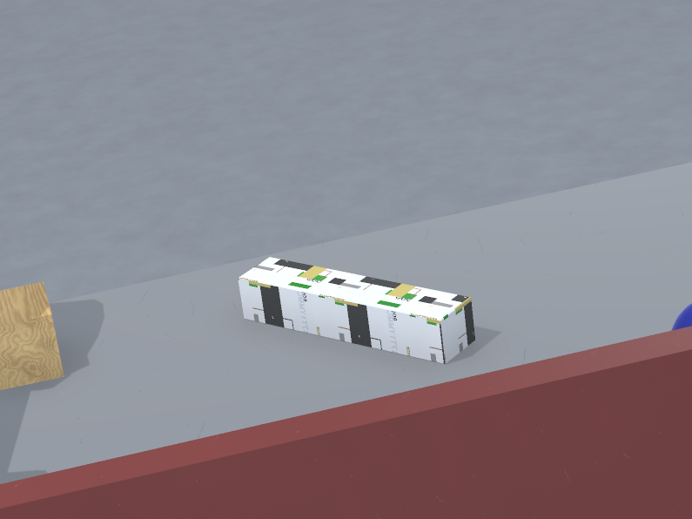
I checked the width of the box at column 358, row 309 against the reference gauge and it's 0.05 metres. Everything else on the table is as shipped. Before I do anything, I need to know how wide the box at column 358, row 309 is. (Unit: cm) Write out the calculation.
True size = 5.0 cm, as given
No estimate is needed, so the answer is 5.0 cm.
